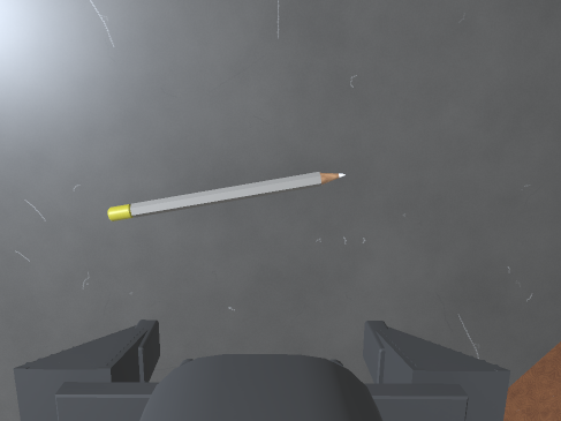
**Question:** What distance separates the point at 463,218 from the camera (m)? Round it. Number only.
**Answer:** 0.26

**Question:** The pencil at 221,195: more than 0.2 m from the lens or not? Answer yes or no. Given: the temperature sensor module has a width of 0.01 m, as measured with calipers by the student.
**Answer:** yes

